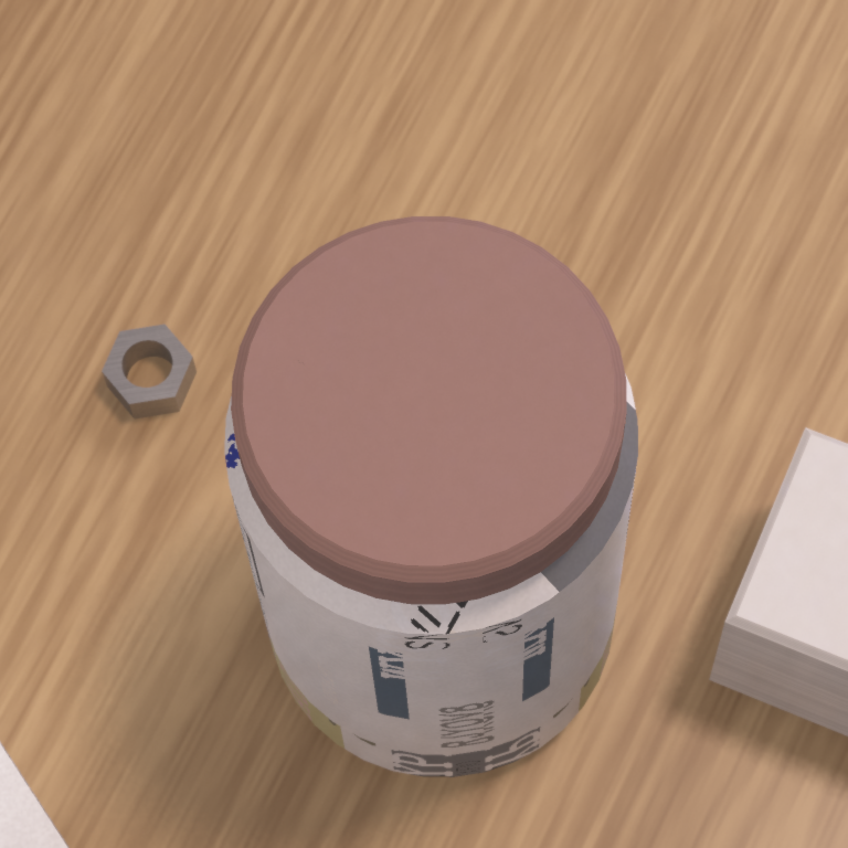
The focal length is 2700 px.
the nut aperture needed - 0.7 inches
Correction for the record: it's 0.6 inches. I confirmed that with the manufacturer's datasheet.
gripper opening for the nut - 0.6 inches
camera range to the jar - 13.8 inches
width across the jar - 2.2 inches
